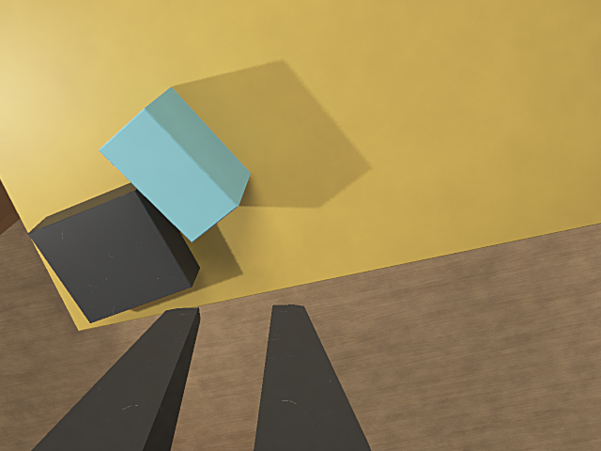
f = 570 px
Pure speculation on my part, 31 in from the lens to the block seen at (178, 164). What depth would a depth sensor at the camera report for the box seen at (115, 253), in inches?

19.9 in

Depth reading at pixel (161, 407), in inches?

4 in

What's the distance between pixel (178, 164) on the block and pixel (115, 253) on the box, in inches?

5.1 in

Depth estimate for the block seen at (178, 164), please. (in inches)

16.8 in

